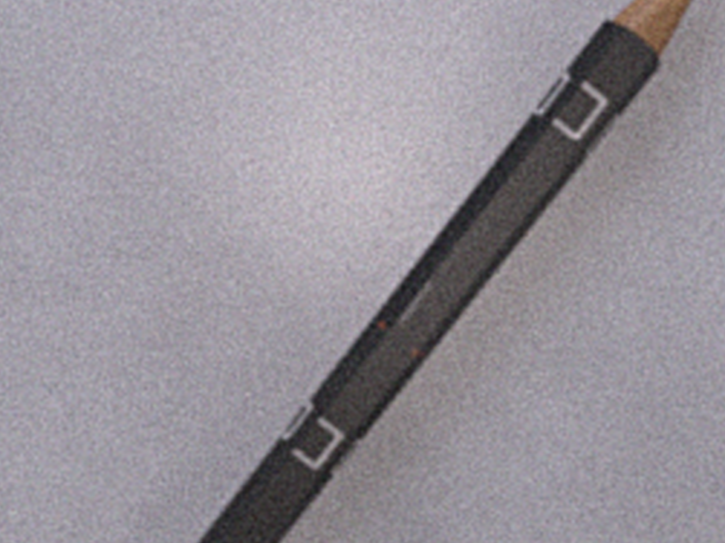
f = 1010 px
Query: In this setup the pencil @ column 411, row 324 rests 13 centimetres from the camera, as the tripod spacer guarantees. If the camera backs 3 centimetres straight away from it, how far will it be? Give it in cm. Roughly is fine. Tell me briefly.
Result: That would be 16 centimetres.
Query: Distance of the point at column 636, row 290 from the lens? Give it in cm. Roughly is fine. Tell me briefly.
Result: The z-distance from the camera to the point at column 636, row 290 is 14 centimetres.
